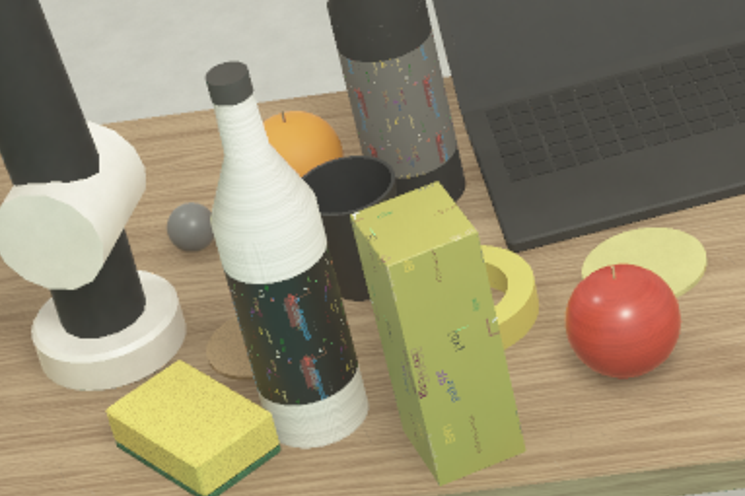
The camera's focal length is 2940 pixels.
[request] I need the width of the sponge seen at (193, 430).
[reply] Roughly 8 cm
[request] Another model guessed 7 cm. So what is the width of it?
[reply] Roughly 8 cm
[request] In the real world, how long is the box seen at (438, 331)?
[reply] Roughly 21 cm
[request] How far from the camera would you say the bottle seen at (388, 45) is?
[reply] Roughly 226 cm
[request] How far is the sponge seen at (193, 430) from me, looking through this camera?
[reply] Roughly 211 cm
